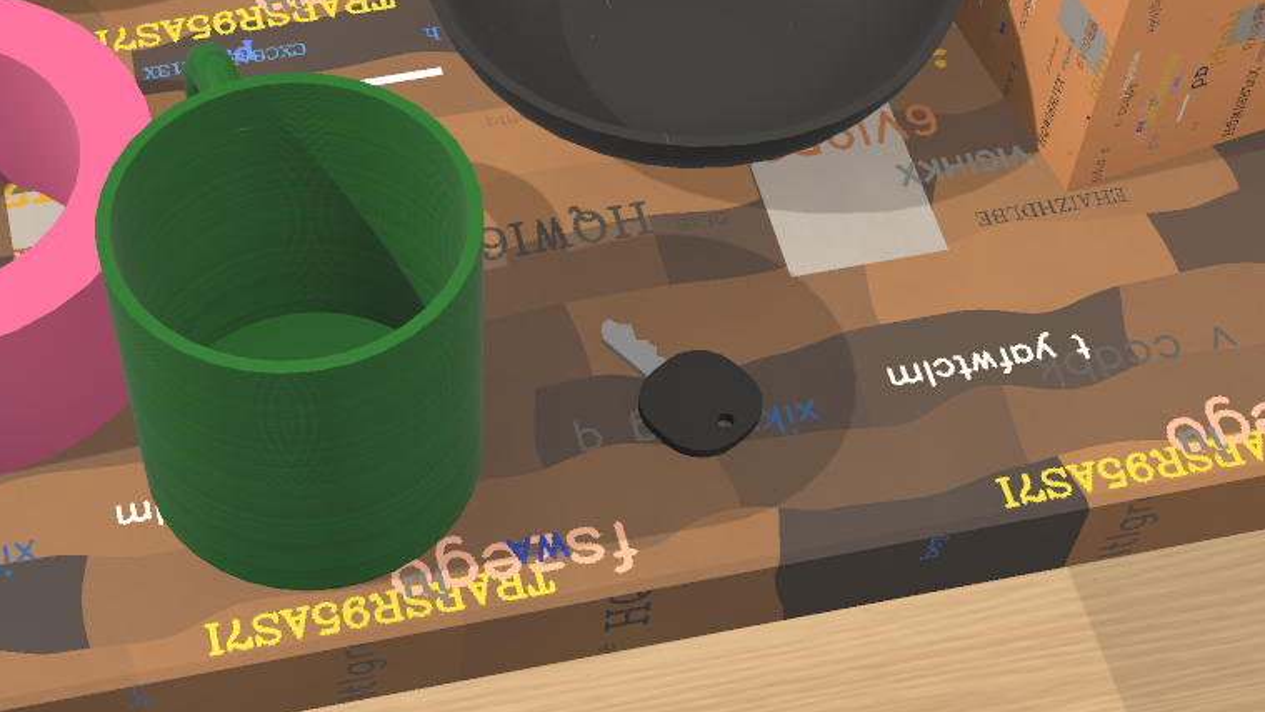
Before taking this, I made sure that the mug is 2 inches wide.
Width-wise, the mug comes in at 2 inches.
